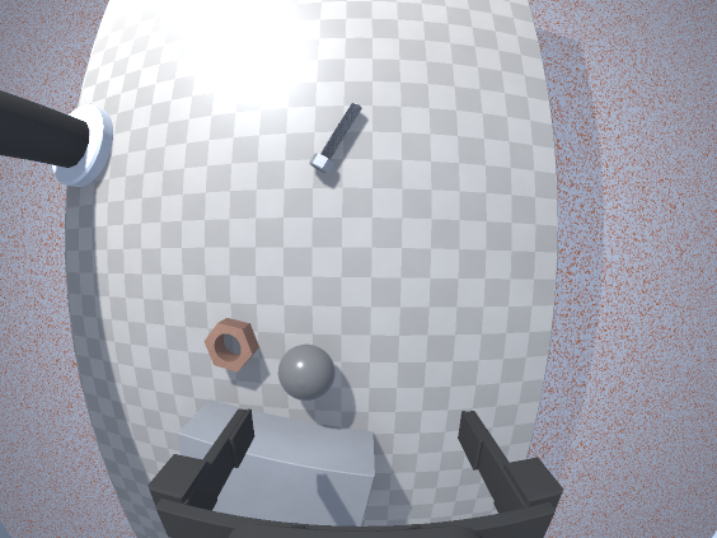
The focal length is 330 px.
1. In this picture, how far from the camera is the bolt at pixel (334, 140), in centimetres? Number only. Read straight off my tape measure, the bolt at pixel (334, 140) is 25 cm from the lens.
25
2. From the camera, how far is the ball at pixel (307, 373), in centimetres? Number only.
23.1
